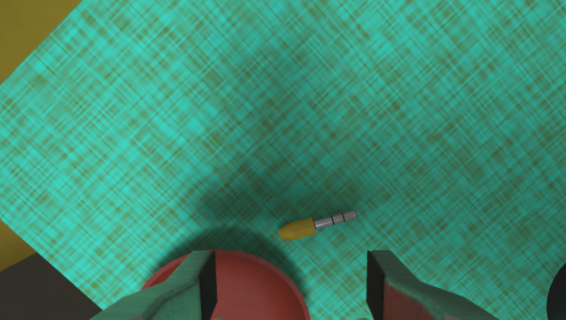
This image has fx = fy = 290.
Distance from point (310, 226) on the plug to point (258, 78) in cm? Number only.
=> 10.3
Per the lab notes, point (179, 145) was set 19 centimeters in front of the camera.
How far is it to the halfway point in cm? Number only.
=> 9.5
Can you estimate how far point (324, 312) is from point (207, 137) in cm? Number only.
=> 14.6
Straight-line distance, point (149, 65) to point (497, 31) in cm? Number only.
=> 22.4
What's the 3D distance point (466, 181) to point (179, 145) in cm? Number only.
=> 19.4
